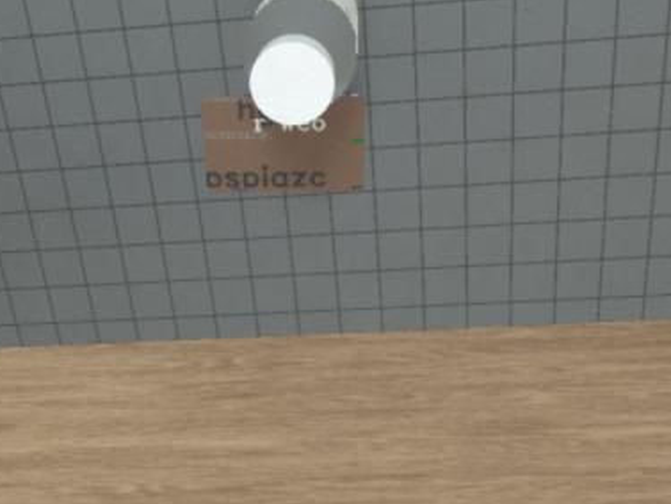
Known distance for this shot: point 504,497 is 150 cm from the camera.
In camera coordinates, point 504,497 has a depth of 150 cm.
